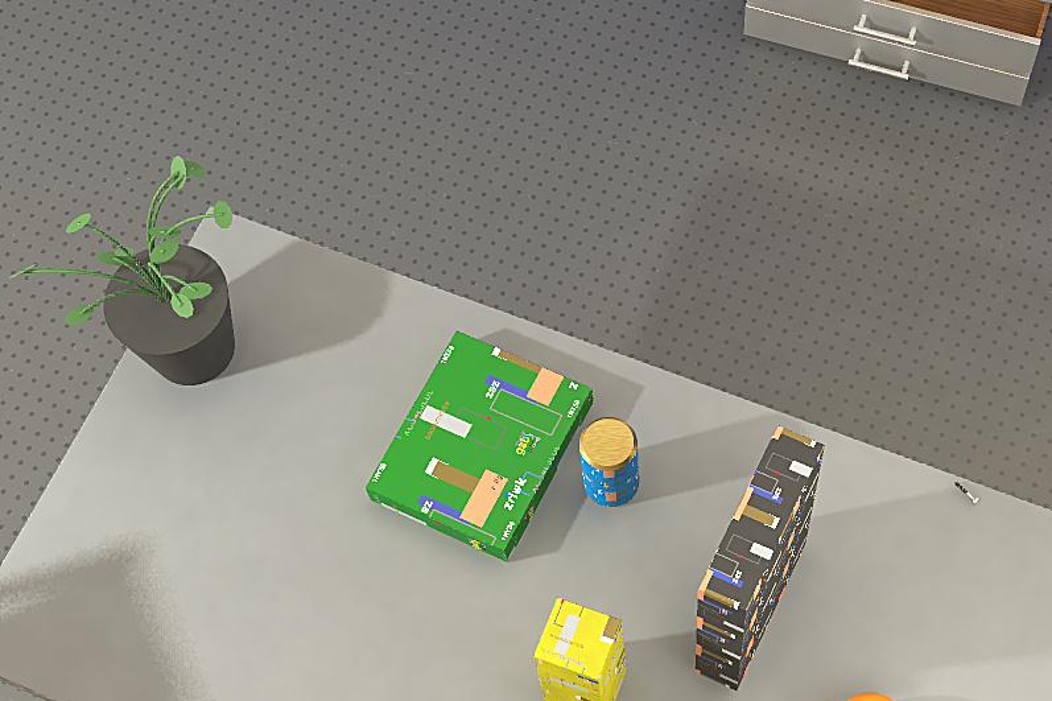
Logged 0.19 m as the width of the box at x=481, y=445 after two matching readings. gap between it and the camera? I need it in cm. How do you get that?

Real span = 19.0 cm (from the question)
Endpoints: (412, 407), (551, 481)
Span in the image = √((551 - 412)² + (481 - 407)²) = 157 px
Focal length ≈ 1770 px
Distance = focal length · real span / span in the image = 1770 · 19.0 / 157 = 214.2 cm
